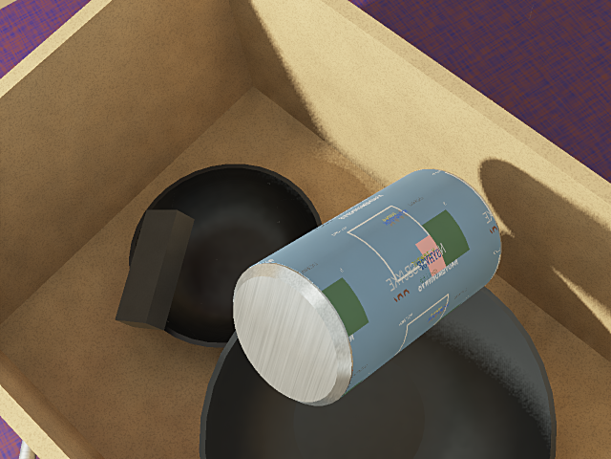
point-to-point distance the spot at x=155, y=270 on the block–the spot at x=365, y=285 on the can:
211 mm
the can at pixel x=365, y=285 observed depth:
408 mm
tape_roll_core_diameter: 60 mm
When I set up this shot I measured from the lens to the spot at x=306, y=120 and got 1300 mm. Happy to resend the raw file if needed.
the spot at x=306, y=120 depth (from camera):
1300 mm
